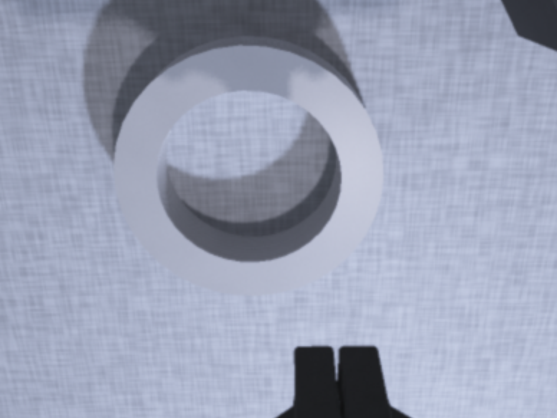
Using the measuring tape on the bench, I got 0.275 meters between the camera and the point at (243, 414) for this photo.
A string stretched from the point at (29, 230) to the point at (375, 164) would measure 0.139 meters.
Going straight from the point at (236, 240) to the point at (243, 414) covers 0.093 meters.
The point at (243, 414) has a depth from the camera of 0.275 meters.
